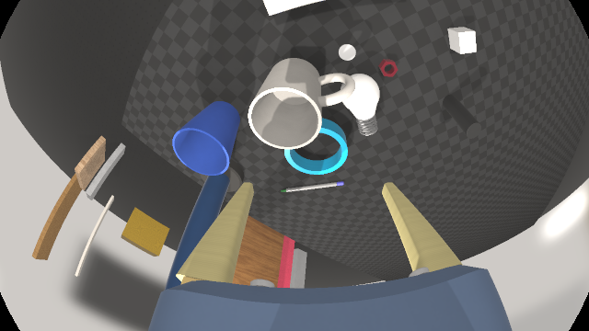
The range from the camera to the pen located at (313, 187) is 37.3 centimeters.
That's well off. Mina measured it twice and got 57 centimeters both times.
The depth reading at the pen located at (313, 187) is 57 centimeters.
